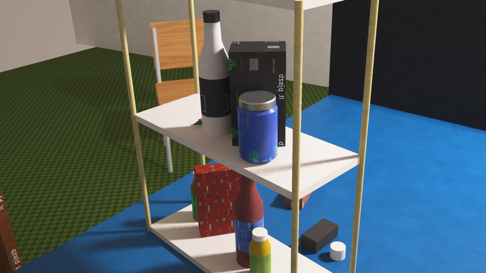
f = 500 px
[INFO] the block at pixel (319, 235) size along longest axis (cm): 9
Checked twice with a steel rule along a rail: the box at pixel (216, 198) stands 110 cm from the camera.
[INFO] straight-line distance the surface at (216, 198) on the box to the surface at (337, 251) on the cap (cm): 29
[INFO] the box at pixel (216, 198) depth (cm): 110
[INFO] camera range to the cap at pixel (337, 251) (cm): 106
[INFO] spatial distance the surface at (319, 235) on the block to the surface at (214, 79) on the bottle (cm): 44
